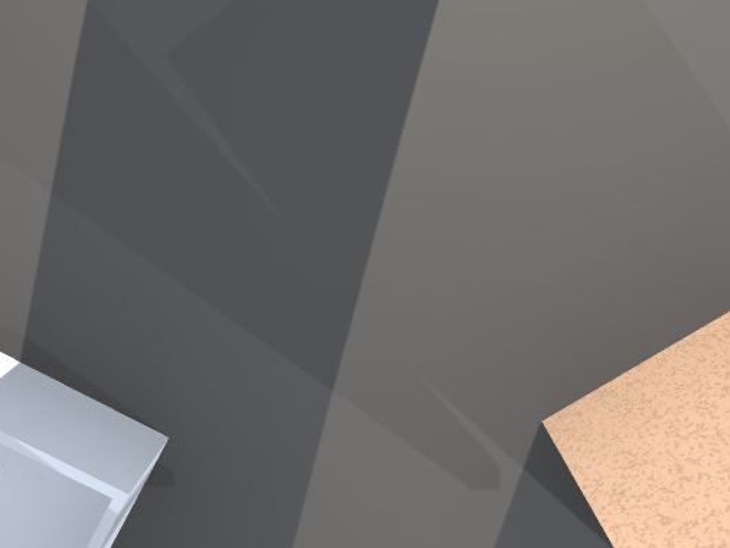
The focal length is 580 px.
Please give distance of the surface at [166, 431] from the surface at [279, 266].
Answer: 2 inches
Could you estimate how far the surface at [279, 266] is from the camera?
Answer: 5.3 inches
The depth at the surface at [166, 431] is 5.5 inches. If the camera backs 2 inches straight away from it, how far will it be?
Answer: 7.5 inches
